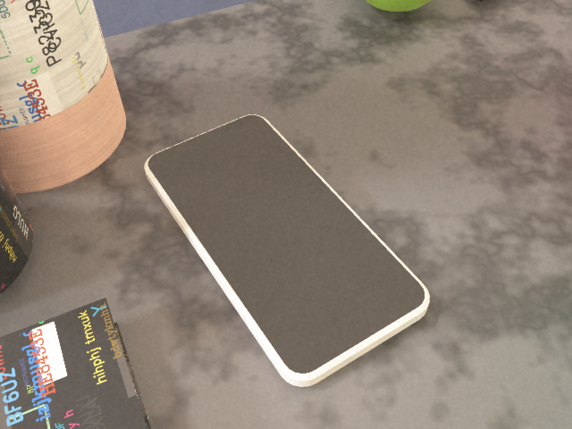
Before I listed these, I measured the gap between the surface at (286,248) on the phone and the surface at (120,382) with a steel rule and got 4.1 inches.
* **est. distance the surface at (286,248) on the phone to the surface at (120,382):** 4.1 inches
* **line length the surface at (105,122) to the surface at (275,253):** 5.3 inches
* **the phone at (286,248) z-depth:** 12.1 inches
